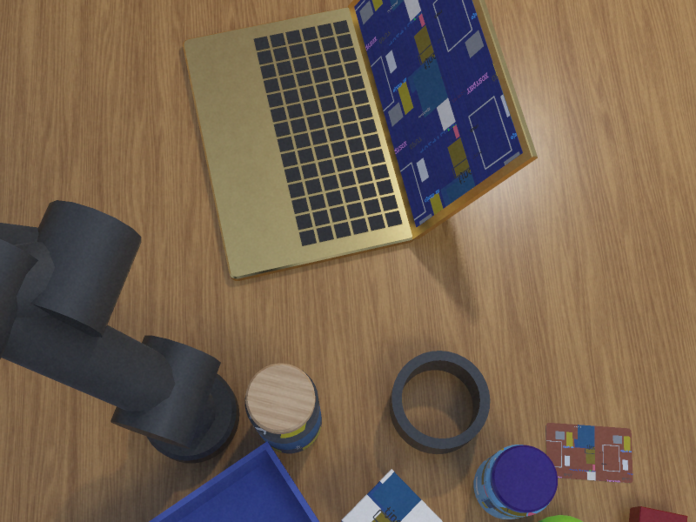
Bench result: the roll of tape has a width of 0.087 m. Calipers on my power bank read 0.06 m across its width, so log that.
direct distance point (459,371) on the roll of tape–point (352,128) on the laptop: 0.262 m
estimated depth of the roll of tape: 0.762 m
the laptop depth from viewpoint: 0.852 m
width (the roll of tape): 0.087 m
